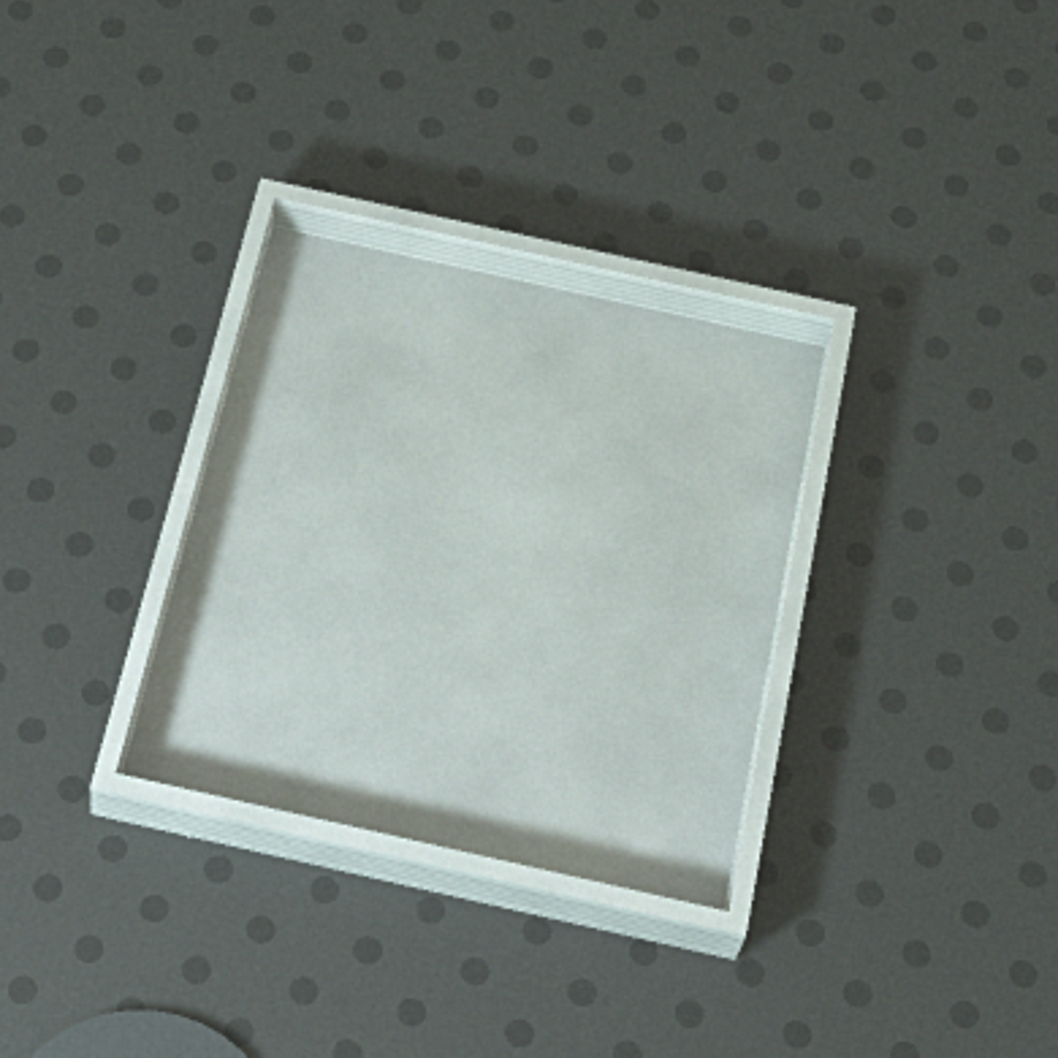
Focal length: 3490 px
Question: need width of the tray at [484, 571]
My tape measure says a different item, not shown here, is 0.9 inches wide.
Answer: ~8 inches

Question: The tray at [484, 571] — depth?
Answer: ~44 inches

